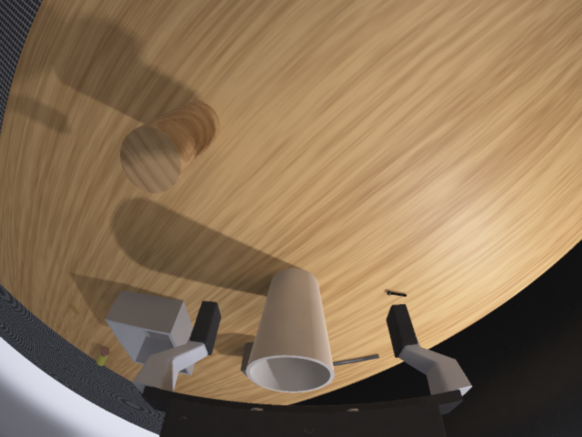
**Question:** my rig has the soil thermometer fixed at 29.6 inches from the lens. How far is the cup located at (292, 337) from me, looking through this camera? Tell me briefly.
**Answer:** 7.3 inches from the camera.

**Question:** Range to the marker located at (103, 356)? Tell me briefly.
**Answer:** I'd say 14.9 inches.

